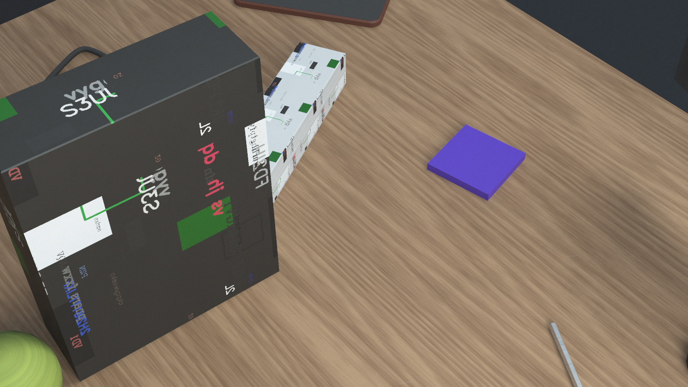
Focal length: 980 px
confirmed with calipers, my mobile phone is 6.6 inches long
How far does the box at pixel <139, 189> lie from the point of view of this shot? I'd estimate 24 inches.
